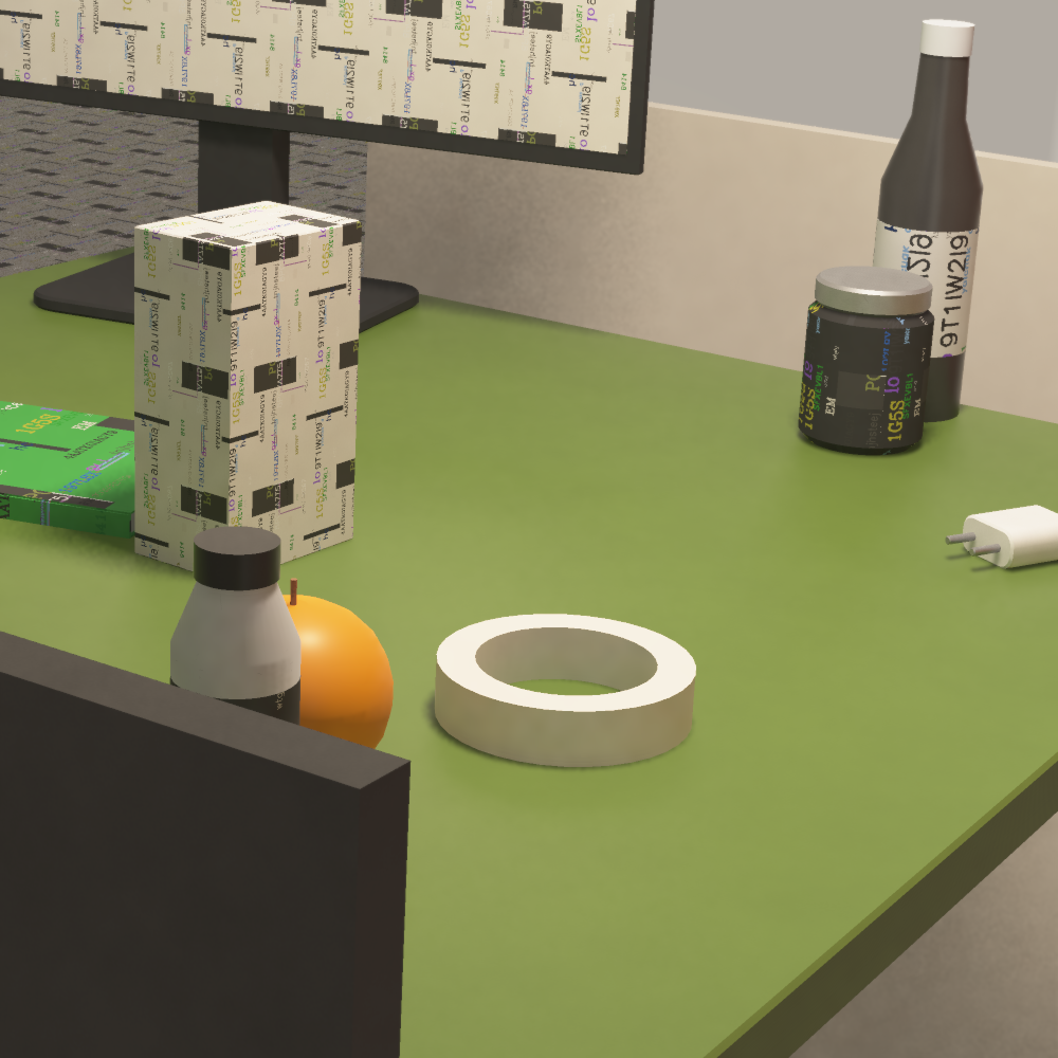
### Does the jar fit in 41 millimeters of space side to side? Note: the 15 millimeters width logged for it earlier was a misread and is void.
nope

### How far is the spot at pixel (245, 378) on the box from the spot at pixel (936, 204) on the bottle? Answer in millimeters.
488 millimeters

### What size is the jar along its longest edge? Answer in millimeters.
109 millimeters

